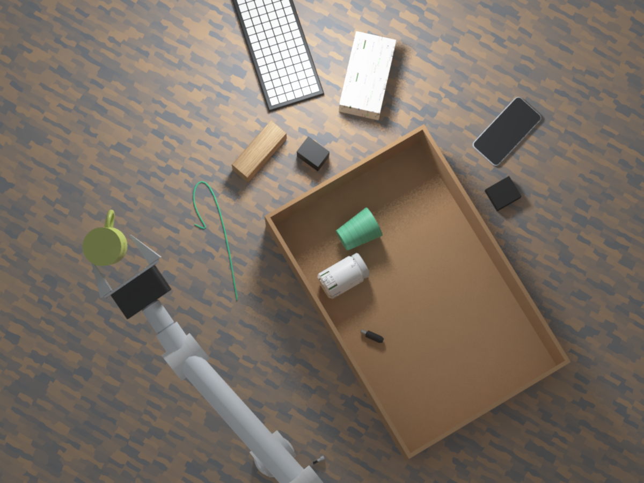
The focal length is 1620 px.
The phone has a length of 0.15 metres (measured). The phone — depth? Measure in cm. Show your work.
Physical size ≈ 15.0 cm (as stated)
Endpoints: (483, 156), (530, 106)
Apparent size = √((530 − 483)² + (156 − 106)²) = 69 px
Distance from the camera = focal length × physical size / apparent size = 1620 × 15.0 / 69 = 352.2 cm
